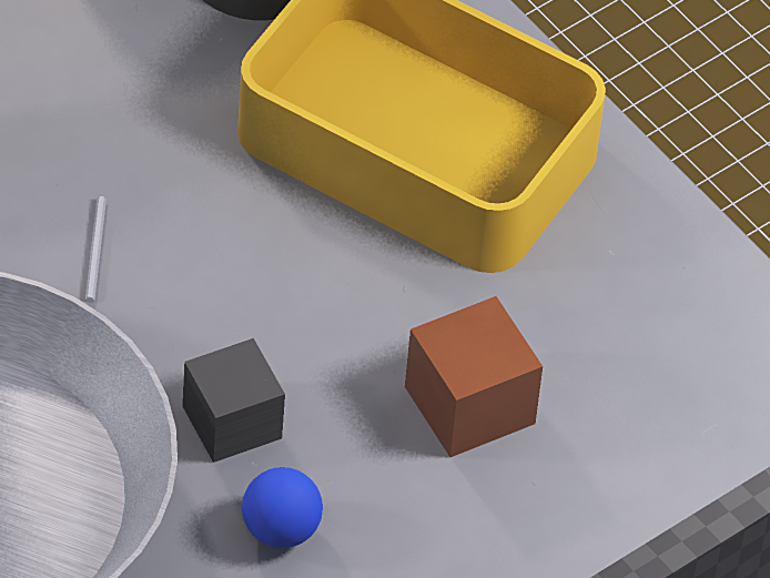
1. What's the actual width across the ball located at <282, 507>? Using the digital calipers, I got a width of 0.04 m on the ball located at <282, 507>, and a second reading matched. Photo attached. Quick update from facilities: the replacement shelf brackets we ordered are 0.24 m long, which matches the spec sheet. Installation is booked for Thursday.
0.04 m.
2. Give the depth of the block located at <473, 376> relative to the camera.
Around 2.91 m.
